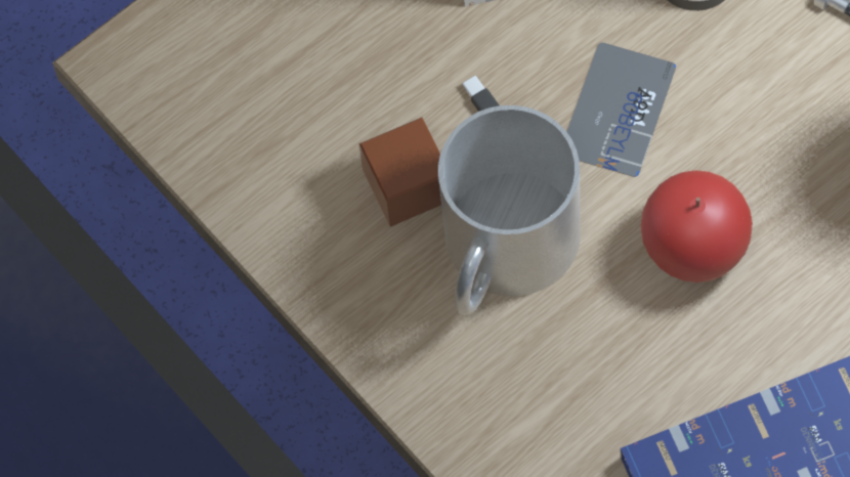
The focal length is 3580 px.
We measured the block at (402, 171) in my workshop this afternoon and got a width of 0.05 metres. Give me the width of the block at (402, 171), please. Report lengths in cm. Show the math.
True span = 5.0 cm (given)
No estimate is needed, so the answer is 5.0 cm.
